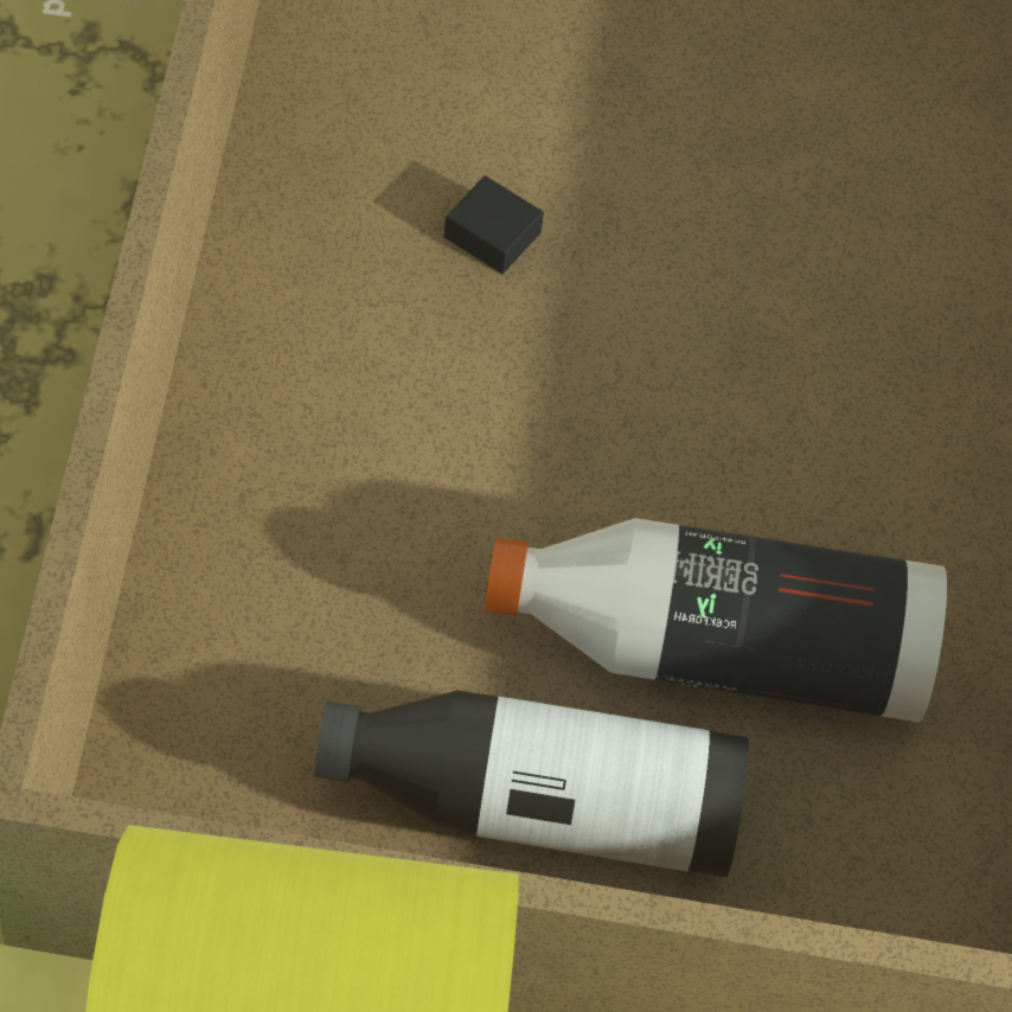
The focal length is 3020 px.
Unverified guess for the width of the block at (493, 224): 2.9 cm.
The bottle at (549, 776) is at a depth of 112.9 cm.
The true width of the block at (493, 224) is 3.6 cm.
